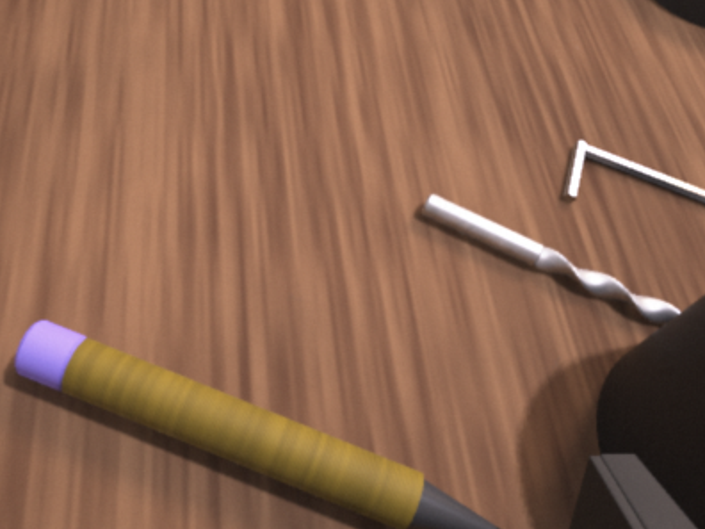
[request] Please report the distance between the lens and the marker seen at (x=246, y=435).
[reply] About 159 mm
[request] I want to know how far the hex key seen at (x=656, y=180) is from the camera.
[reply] About 257 mm
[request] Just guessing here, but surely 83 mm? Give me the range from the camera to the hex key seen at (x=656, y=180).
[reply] About 257 mm
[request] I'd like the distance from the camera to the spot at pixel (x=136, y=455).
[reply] About 164 mm
